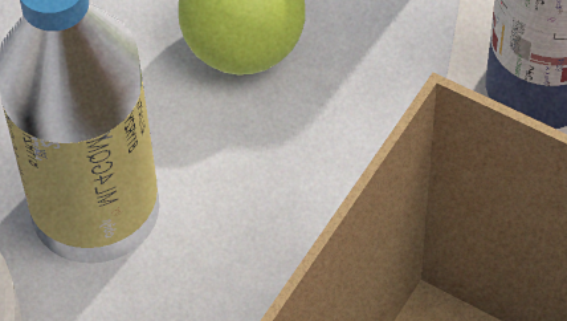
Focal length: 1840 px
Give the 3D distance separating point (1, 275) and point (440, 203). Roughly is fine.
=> roughly 8 in
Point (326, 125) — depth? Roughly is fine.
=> roughly 38 in
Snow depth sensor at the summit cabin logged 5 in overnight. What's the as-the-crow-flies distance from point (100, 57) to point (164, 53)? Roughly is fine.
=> roughly 7 in
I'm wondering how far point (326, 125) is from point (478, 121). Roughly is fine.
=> roughly 8 in
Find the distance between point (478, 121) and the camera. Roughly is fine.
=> roughly 31 in
